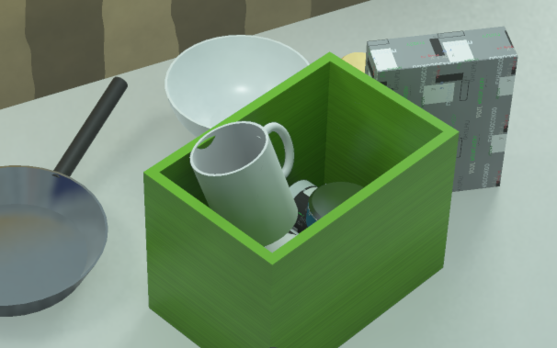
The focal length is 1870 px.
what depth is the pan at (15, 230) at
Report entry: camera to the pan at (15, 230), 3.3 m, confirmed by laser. 3.3 m
